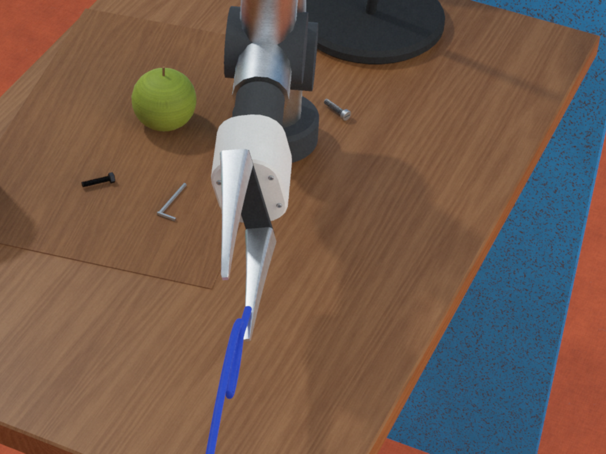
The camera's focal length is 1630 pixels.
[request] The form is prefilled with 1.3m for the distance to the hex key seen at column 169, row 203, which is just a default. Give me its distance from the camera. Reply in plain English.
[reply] Close to 1.56m.
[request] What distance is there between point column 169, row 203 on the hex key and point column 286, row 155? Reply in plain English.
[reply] It's about 0.2m.
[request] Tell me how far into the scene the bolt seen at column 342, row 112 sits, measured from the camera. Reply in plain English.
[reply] Close to 1.67m.
